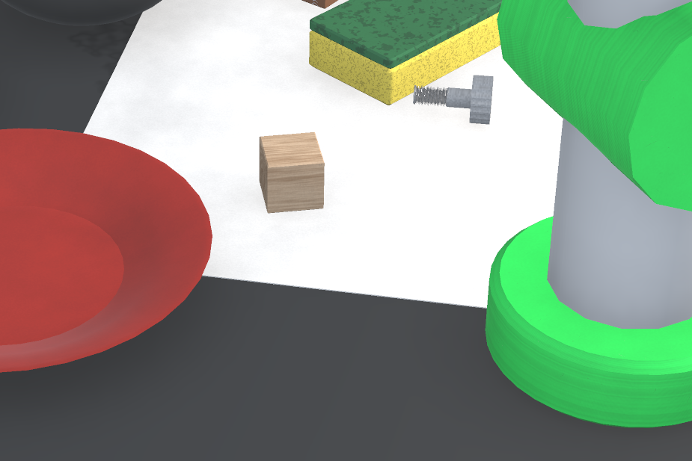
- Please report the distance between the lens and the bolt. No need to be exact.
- 98 centimetres
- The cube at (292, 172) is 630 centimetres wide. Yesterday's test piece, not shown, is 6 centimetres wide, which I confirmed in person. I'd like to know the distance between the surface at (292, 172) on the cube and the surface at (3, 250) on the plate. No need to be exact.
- 14 centimetres
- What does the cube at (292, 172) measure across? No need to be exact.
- 630 centimetres can't be right. It looks like about 3 centimetres.
